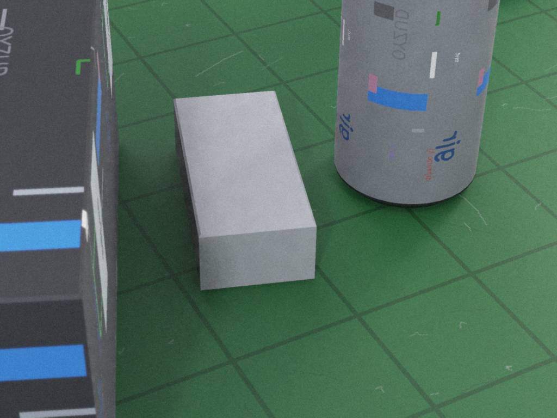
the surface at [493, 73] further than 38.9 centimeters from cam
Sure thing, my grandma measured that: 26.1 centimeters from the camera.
No
